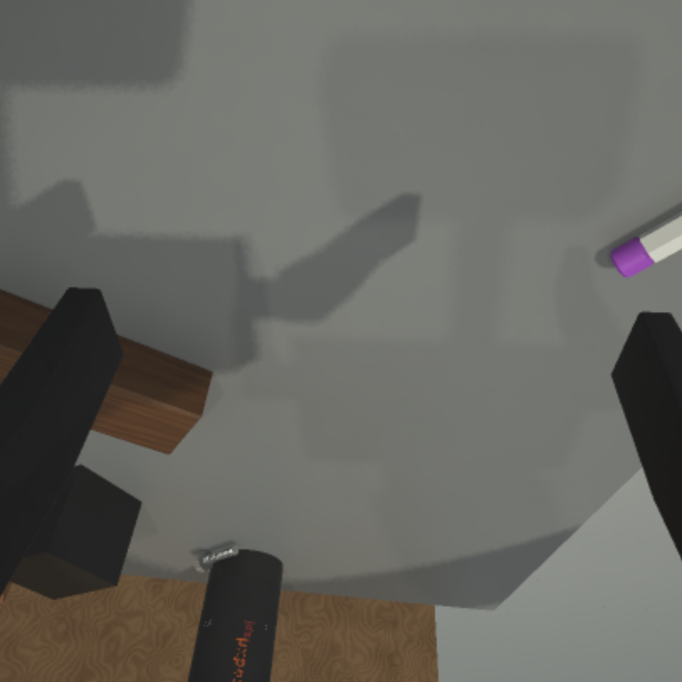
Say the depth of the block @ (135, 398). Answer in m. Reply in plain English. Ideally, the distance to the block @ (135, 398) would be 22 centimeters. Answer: Approximately 0.228 m.
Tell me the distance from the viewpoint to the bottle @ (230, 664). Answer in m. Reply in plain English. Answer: I'd estimate 0.34 m.
